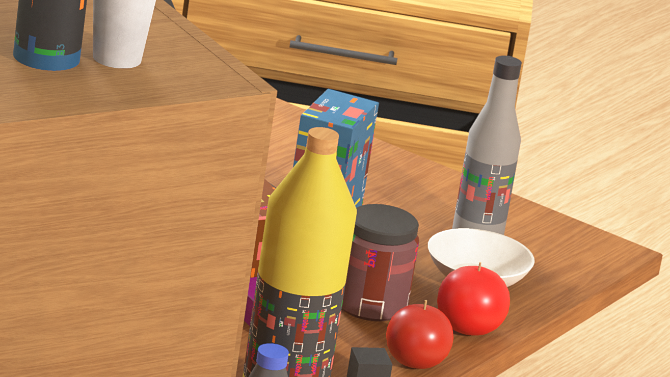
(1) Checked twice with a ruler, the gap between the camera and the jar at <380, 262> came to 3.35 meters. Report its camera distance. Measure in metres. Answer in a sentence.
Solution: That's 3.35 meters.
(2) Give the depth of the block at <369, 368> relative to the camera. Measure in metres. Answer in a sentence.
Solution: The depth is 3.22 meters.
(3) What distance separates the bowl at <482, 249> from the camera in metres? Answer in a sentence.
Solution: It's 3.55 meters away.
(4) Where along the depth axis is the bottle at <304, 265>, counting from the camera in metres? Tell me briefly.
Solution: 3.06 meters from the camera.
